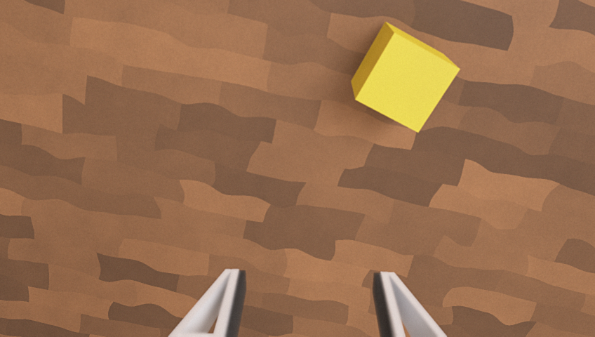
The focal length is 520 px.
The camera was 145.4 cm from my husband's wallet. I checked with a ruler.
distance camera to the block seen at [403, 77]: 16.7 cm.
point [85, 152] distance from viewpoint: 20.7 cm.
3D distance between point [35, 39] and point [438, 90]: 14.4 cm.
